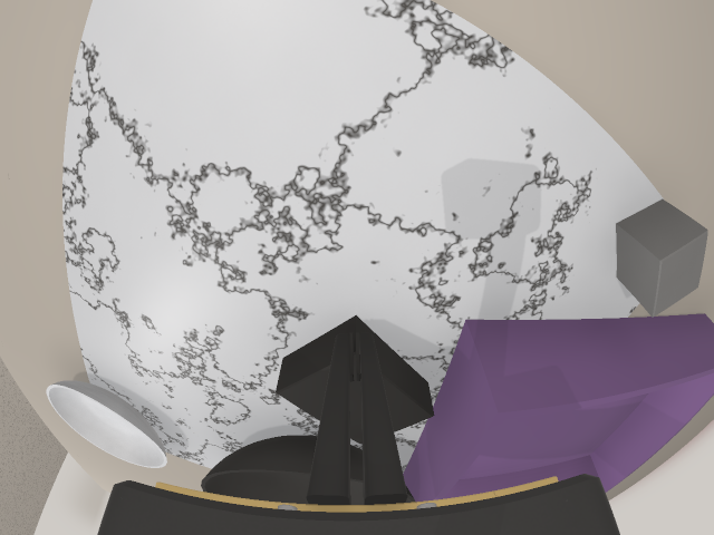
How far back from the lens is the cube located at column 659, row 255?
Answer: about 10.2 cm
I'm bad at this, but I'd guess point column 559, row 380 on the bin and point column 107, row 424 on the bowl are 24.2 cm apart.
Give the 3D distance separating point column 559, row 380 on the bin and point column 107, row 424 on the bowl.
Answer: about 36.8 cm
